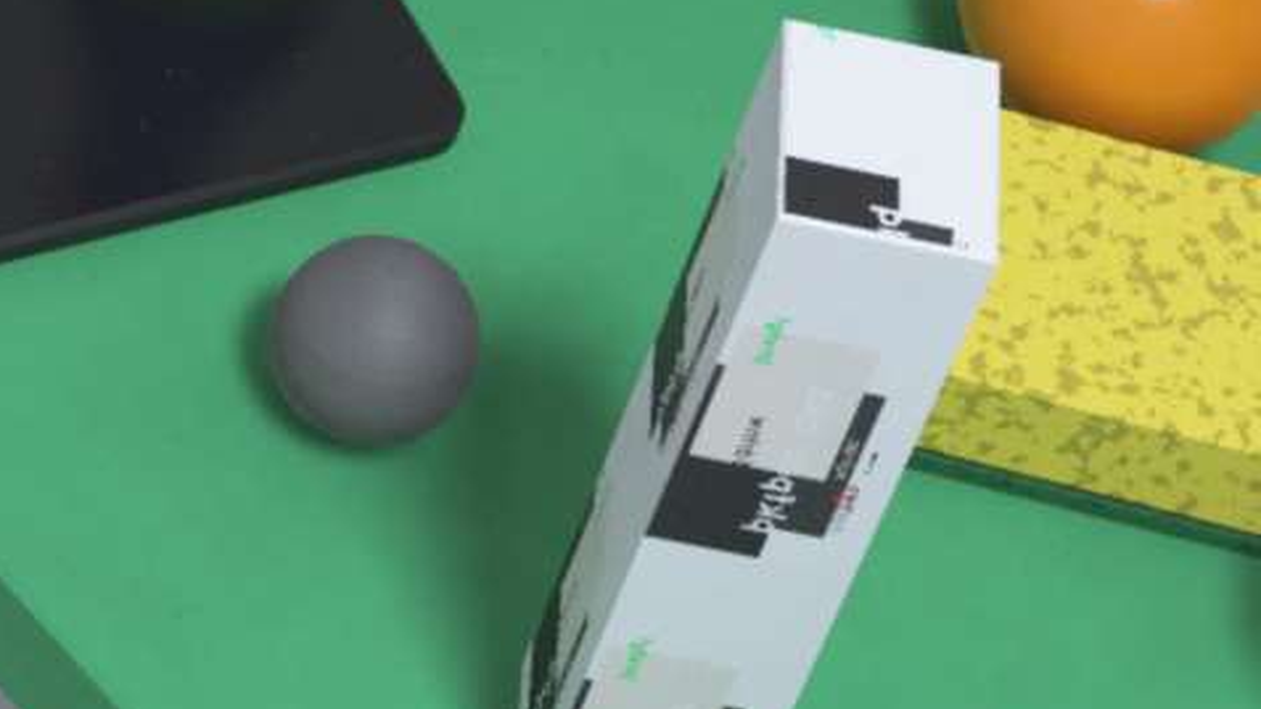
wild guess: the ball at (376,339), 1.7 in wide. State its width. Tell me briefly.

Around 1.5 in, I'd say.

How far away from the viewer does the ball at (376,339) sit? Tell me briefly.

Its depth is about 48.9 in.

